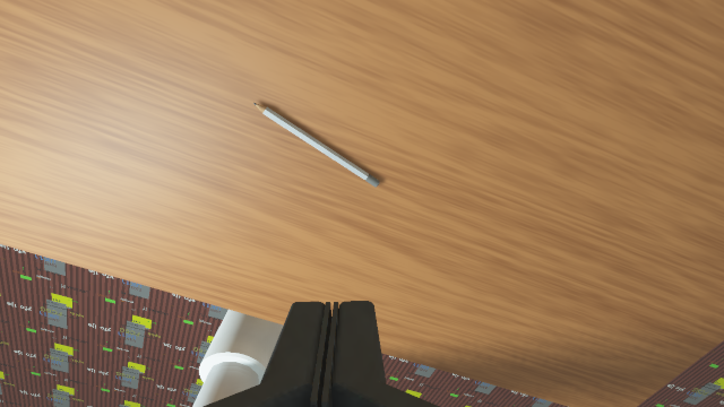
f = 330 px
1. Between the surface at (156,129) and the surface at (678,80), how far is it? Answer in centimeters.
43.9 cm
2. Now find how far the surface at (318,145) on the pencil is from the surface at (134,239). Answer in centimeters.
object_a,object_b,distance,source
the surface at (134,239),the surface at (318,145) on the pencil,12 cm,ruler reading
12 cm
